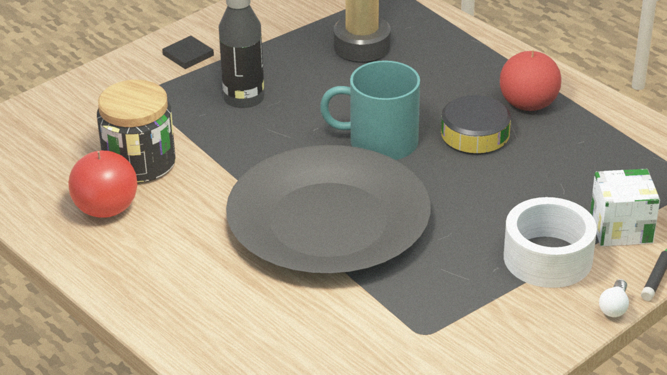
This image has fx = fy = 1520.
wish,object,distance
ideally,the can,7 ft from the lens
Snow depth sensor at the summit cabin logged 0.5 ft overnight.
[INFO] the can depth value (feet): 6.1
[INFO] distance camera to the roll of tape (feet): 5.4
